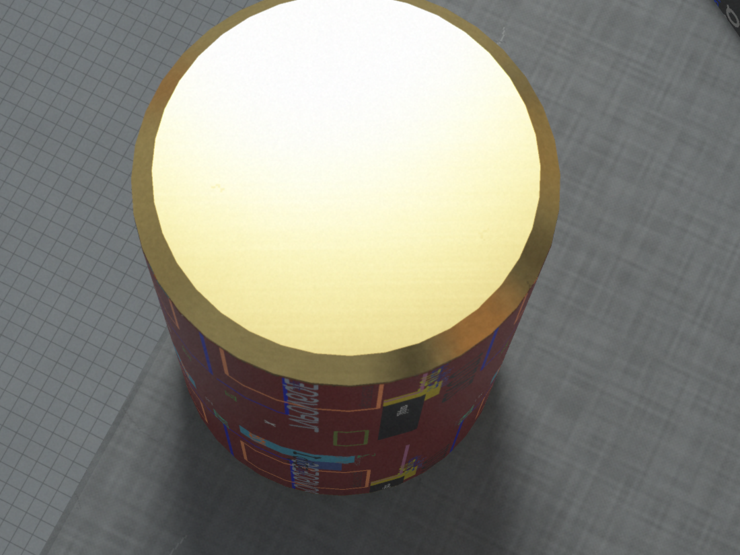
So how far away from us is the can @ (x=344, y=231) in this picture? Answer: The distance from the camera to the can @ (x=344, y=231) is 0.268 meters.
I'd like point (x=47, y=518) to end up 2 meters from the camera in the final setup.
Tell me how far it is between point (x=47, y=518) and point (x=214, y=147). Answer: Measured in 3D, the distance from point (x=47, y=518) to point (x=214, y=147) is 0.857 meters.
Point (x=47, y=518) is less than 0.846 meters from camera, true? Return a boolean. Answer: false
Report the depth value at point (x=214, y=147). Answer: Point (x=214, y=147) has a depth from the camera of 0.272 meters.
